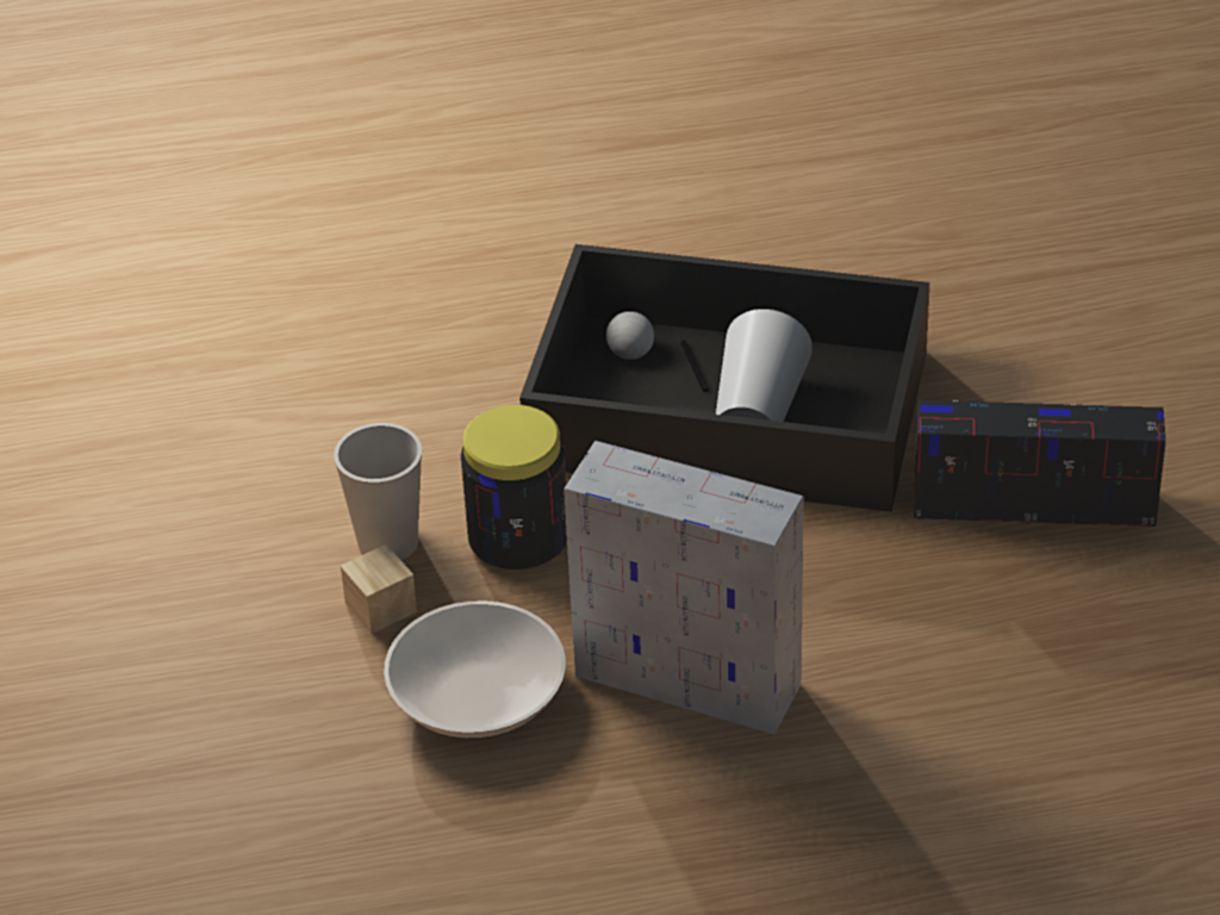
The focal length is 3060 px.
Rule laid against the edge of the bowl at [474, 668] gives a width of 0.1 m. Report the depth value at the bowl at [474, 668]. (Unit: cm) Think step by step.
True span ~ 10.0 cm (from the question)
Edges: (385, 669), (564, 669)
Apparent span = 564 - 385 = 179 px
Depth = focal length * true span / apparent span = 3060 * 10.0 / 179 = 170.9 cm
